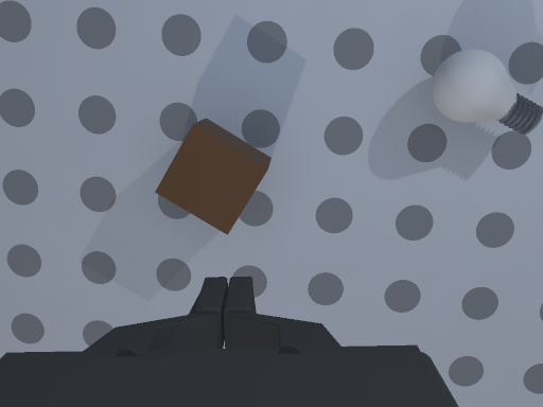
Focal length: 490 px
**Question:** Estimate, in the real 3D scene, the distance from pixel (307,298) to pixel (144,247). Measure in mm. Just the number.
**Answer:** 106

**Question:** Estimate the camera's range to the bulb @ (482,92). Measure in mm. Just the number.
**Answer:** 236

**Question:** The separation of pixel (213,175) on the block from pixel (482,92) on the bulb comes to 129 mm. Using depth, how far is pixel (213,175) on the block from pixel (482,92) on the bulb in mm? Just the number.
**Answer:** 129

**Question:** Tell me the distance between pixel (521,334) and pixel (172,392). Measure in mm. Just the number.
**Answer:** 267

